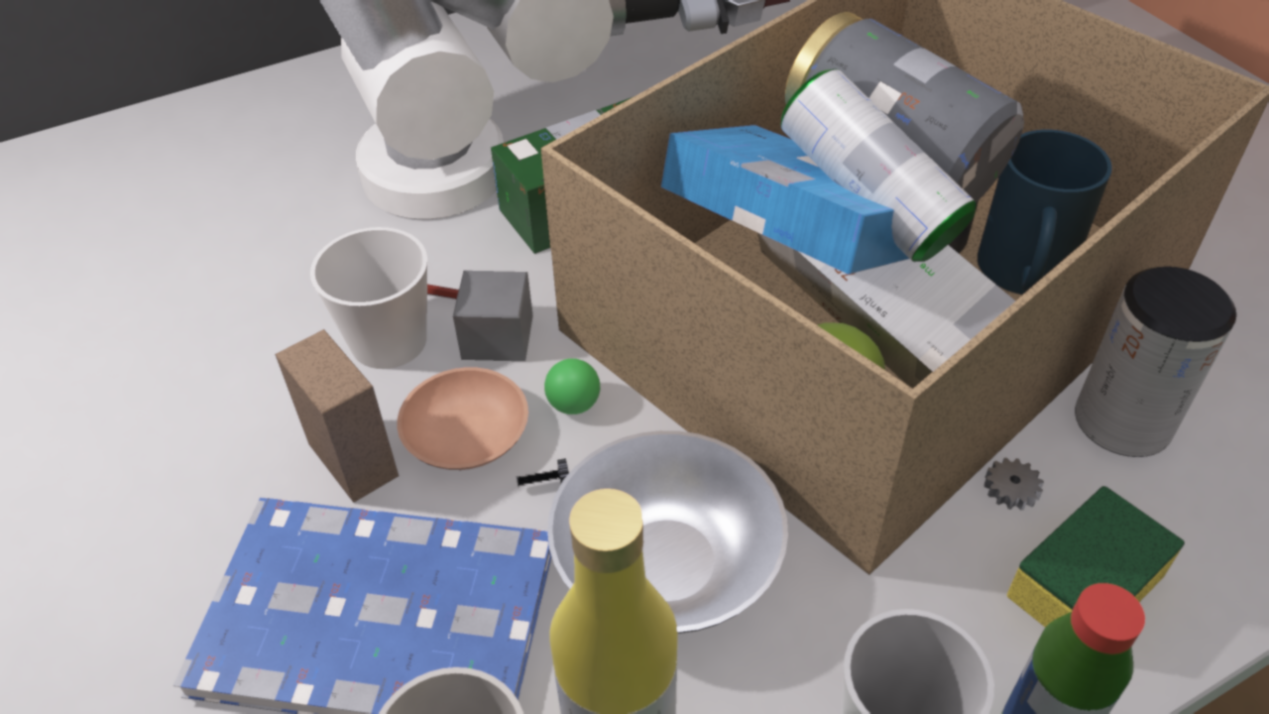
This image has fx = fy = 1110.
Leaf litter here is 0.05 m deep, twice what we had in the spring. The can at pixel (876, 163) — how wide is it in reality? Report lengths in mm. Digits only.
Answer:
49
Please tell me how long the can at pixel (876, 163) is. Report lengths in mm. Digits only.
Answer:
138
